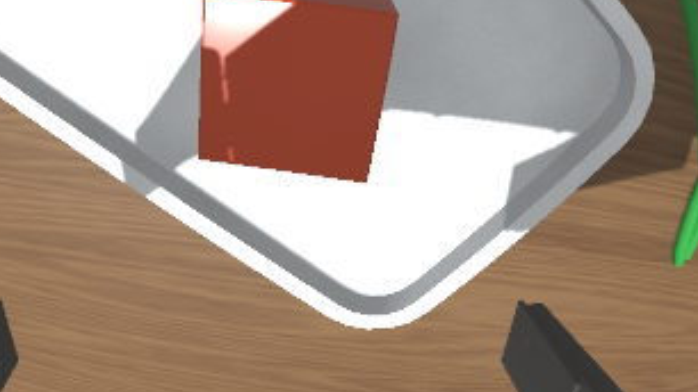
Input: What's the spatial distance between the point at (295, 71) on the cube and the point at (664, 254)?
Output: 15.4 cm
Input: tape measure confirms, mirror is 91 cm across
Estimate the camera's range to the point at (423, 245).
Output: 16.6 cm
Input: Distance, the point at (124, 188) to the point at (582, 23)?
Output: 14.6 cm
